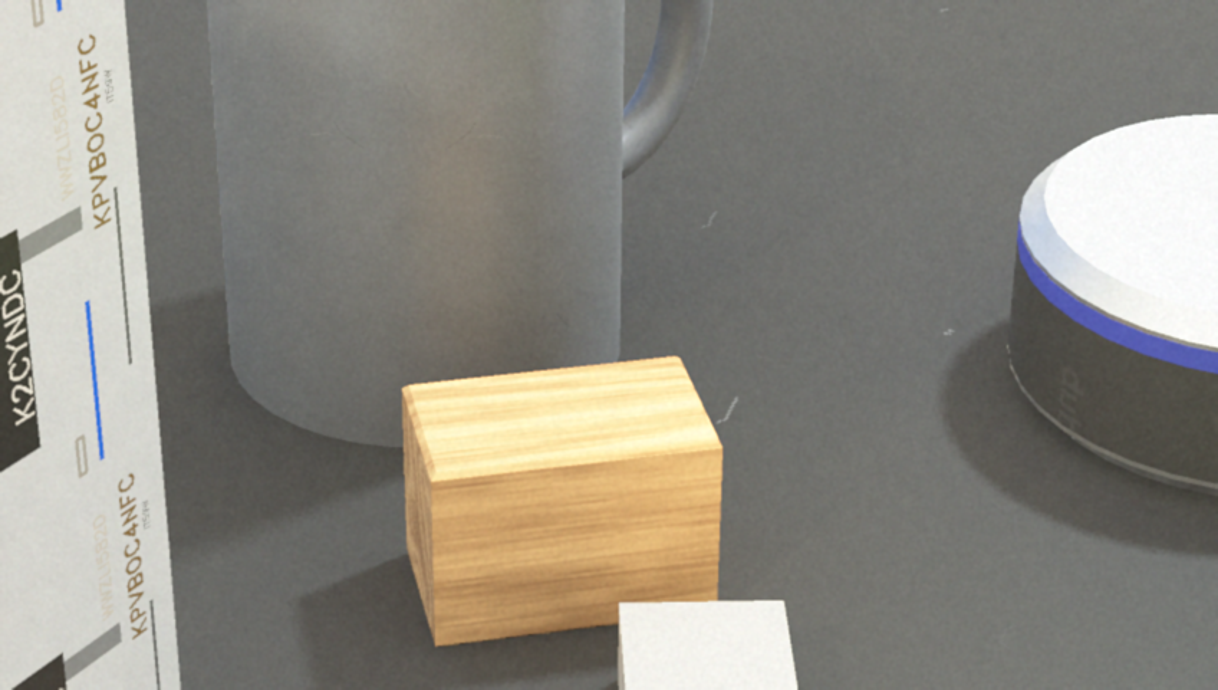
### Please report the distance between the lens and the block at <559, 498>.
442 millimetres or so.

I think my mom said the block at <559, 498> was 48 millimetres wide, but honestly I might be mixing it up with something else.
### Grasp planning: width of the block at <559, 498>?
51 millimetres wide.

